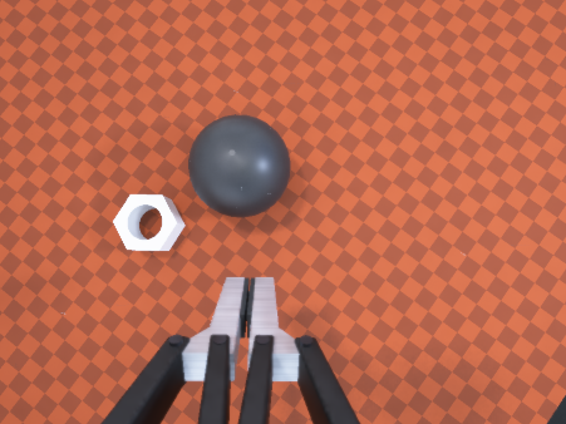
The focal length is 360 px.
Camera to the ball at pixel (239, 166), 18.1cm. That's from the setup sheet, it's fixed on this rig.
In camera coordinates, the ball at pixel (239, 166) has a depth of 18.1cm.
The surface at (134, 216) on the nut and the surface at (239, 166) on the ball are 8.8cm apart.
